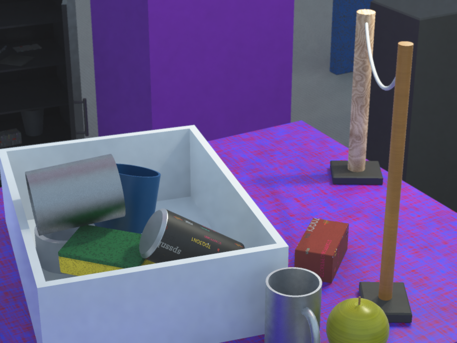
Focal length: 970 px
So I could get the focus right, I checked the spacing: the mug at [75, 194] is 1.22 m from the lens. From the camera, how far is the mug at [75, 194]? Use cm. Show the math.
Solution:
Distance from the camera ≈ 122.0 cm (your figure)
Answer: 122.0 cm
